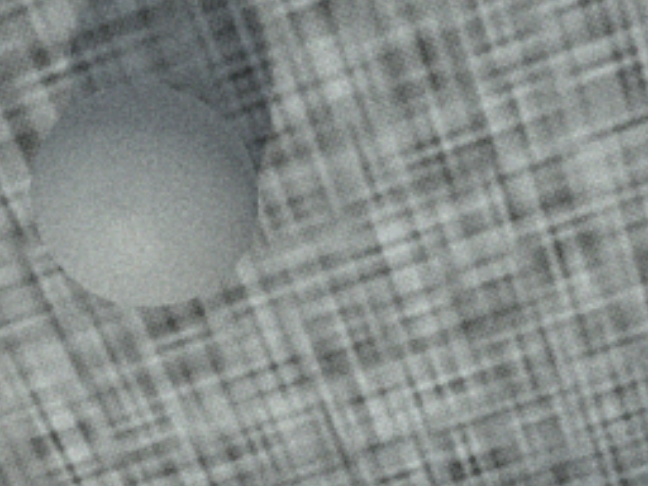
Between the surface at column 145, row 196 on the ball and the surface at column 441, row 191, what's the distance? 10 centimeters.
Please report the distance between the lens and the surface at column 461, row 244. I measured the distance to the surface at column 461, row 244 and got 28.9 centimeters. 28.9 centimeters.
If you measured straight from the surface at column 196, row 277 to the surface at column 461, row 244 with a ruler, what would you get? 9.1 centimeters.
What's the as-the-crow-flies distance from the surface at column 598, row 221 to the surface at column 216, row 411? 14.4 centimeters.
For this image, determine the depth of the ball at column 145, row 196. 23.1 centimeters.
